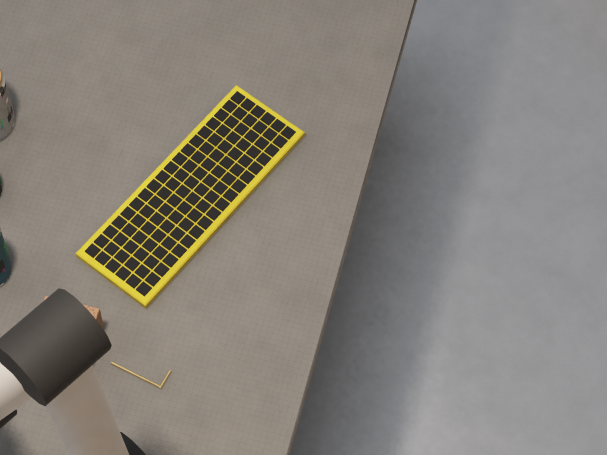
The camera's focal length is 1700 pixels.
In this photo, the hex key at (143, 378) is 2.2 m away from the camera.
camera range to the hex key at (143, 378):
2.2 m
